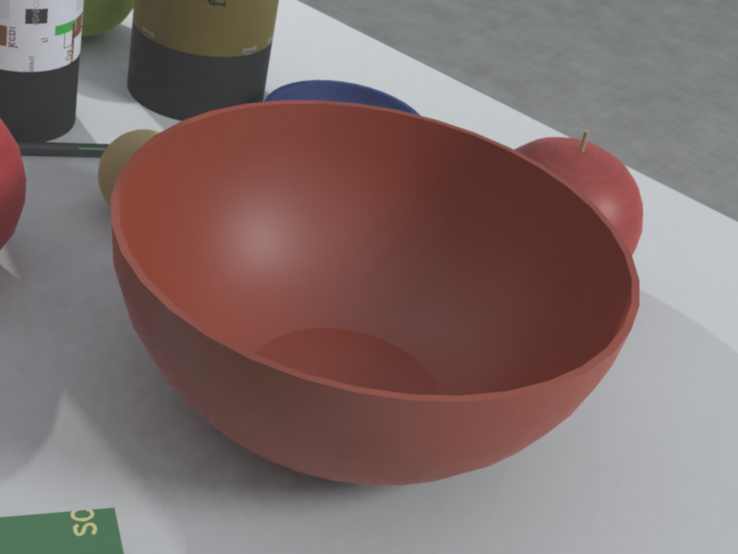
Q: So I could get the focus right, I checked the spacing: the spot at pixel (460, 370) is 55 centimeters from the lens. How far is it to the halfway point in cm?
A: Going by the figure you gave, it's 27.5 centimeters.
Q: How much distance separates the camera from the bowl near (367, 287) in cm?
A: It's 57.8 centimeters away.
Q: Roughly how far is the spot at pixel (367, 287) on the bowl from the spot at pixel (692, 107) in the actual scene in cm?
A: It comes to 199.2 centimeters.
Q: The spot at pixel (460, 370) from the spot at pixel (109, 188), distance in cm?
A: It comes to 17.8 centimeters.
